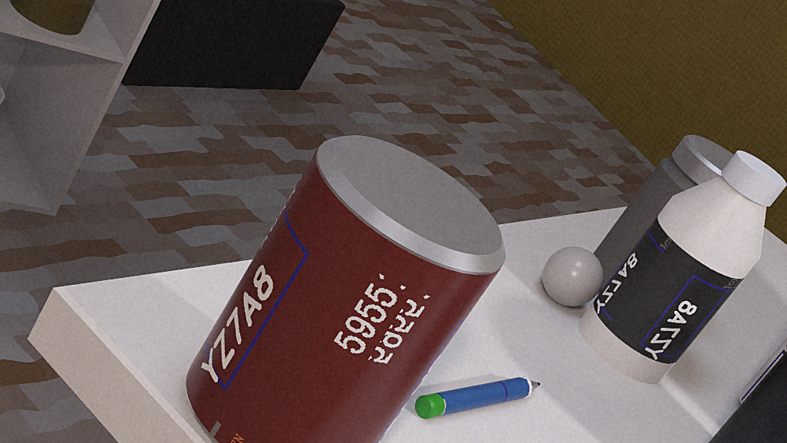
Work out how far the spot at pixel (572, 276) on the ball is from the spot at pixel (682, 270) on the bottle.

approx 6.4 cm

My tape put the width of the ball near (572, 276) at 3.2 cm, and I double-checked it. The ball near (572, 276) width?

The stated value is 3.2 cm.

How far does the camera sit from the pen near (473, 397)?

56.8 cm.

